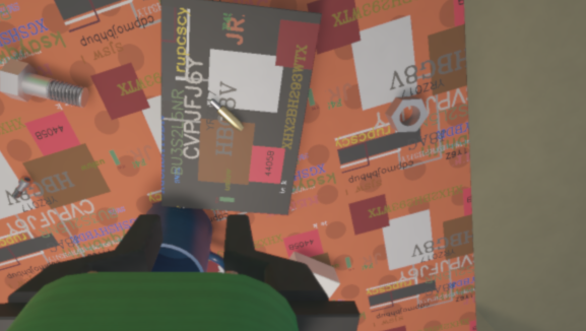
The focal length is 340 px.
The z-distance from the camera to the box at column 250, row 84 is 30.3 cm.
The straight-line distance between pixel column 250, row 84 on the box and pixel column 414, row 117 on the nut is 17.4 cm.
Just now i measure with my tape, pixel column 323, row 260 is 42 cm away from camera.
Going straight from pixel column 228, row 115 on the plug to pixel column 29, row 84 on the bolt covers 17.8 cm.
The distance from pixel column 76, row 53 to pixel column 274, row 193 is 23 cm.
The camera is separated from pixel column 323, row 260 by 42 cm.
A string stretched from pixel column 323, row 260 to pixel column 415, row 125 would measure 19 cm.
